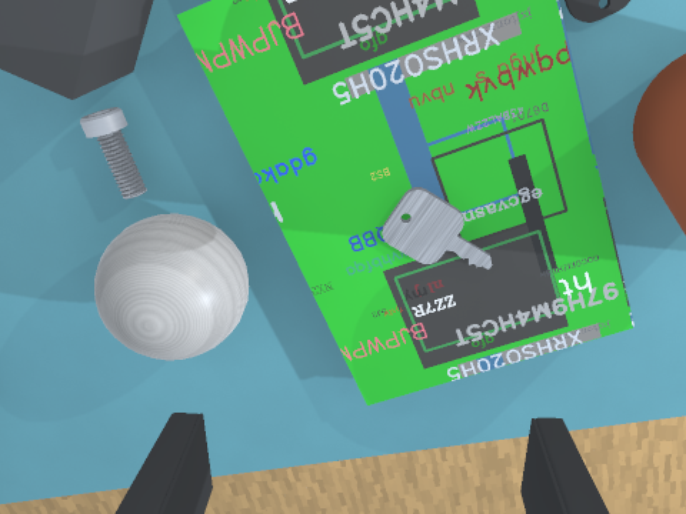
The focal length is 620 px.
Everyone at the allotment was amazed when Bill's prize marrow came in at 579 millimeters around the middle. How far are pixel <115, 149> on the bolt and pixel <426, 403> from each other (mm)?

179

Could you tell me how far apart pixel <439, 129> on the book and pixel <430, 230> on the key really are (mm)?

39

